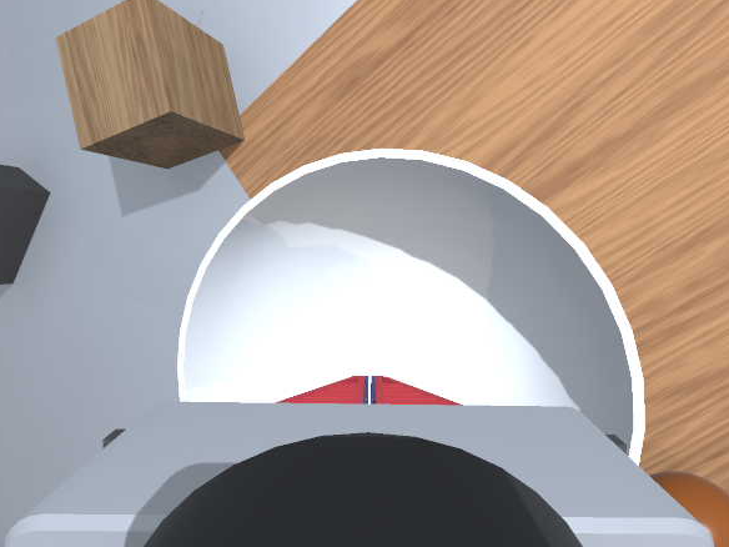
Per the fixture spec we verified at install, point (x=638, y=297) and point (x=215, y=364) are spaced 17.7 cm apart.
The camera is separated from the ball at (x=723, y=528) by 14 cm.
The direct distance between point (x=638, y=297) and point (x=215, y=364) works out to 17.7 cm.
